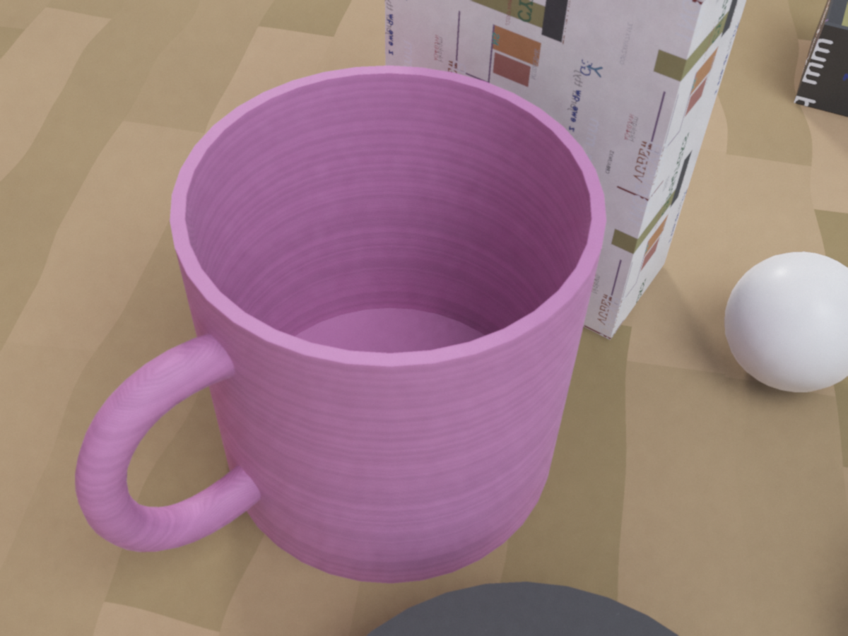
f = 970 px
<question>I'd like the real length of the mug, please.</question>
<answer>0.124 metres</answer>
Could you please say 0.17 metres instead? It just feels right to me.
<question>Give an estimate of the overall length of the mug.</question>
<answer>0.124 metres</answer>
